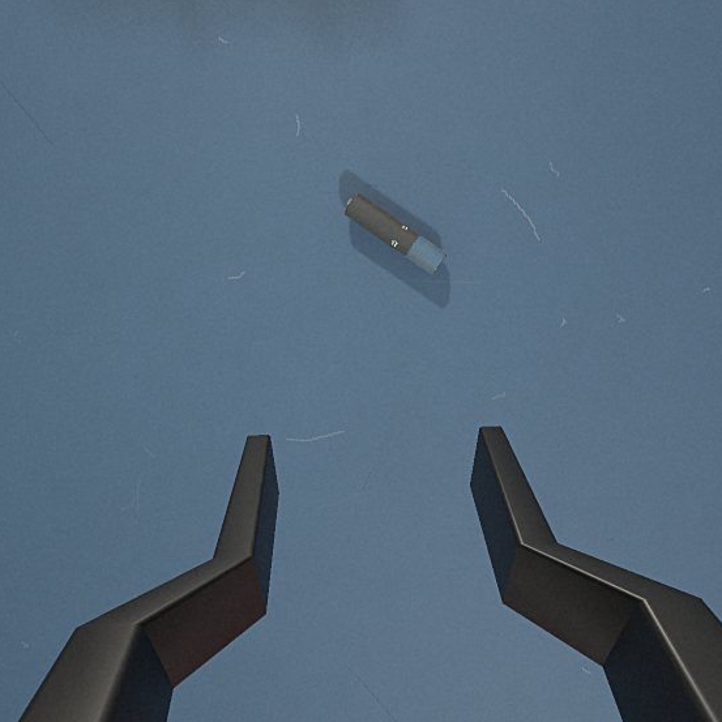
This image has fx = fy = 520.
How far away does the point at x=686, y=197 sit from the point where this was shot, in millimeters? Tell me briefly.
The point at x=686, y=197 sits about 208 millimeters away.
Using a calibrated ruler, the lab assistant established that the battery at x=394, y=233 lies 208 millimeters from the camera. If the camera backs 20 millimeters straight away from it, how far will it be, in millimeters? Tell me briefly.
Going by the figure you gave, it's 228 millimeters.
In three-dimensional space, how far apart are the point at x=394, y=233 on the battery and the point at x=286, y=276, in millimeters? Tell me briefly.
I get 50 millimeters.
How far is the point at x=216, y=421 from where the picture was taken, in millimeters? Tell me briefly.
The depth is 233 millimeters.
